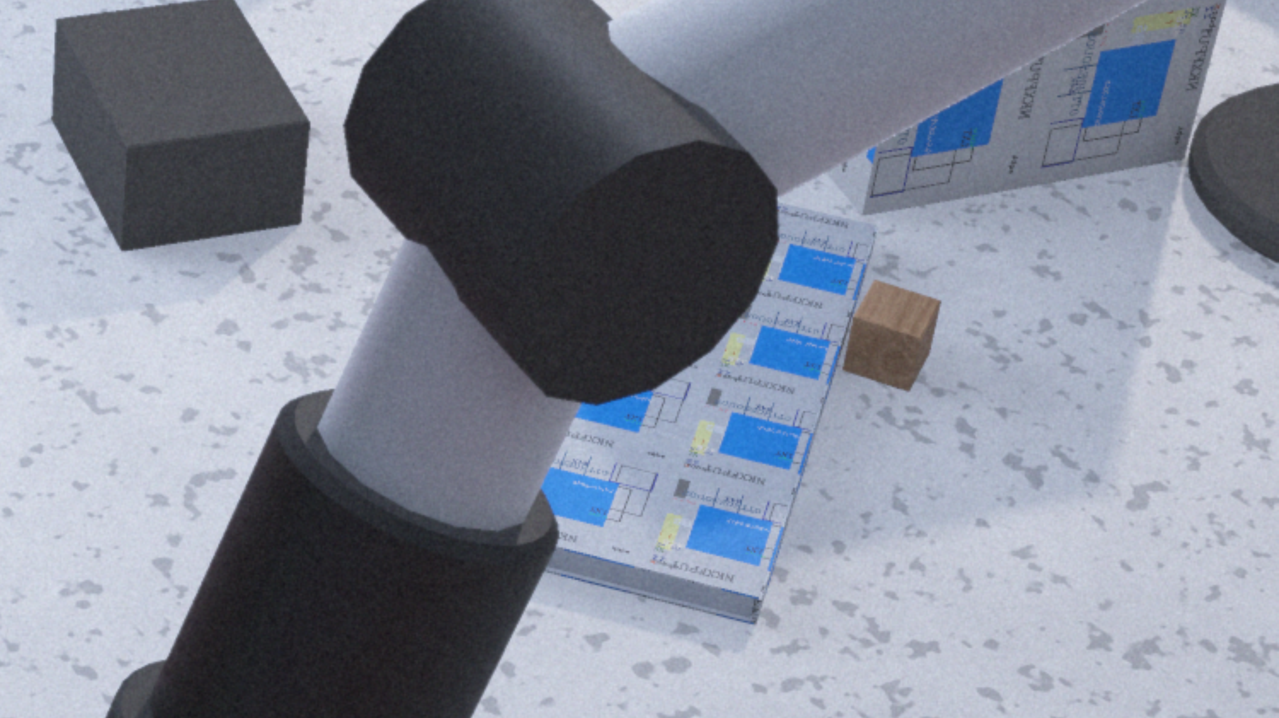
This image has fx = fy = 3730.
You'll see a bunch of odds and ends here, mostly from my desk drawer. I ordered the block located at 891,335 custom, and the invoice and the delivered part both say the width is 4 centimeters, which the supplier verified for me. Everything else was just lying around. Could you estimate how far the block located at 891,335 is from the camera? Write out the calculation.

True span = 4.0 cm, as given
Endpoints: (853, 323), (931, 348)
Span in pixels = √((931 - 853)² + (348 - 323)²) = 82 px
Distance = focal length · true span / span in pixels = 3730 · 4.0 / 82 = 182.0 cm
